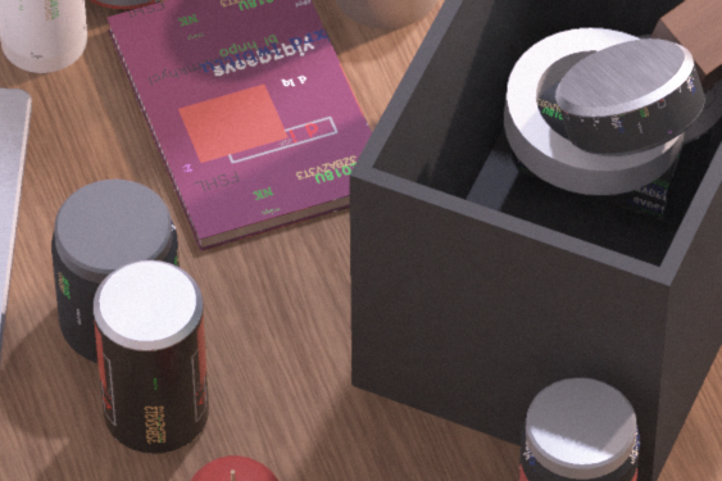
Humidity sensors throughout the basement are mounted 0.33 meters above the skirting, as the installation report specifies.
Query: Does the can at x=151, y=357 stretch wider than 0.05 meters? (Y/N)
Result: Y.
